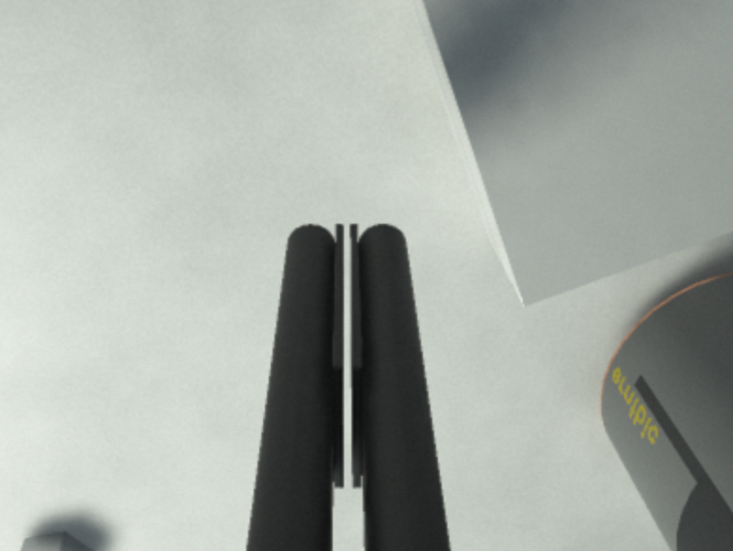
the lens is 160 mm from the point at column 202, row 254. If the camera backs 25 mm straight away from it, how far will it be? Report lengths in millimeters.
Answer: That would be 185 mm.
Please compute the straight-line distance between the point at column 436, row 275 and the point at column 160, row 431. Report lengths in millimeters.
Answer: I get 70 mm.
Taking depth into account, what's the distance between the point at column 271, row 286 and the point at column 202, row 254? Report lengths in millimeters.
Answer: Straight line: 16 mm.
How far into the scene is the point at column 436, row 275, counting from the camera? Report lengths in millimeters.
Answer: That's 168 mm.
